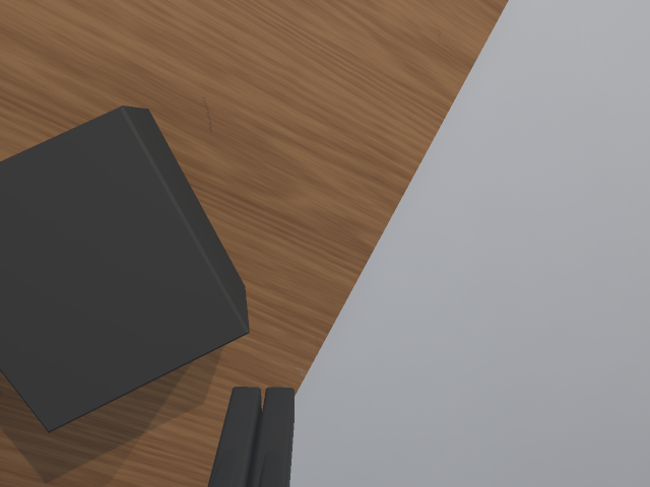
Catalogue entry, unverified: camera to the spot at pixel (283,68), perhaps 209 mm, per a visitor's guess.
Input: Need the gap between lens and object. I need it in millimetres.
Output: 153 mm.
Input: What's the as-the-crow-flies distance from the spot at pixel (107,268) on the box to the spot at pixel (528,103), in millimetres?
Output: 150 mm.
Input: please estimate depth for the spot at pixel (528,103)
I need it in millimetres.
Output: 175 mm.
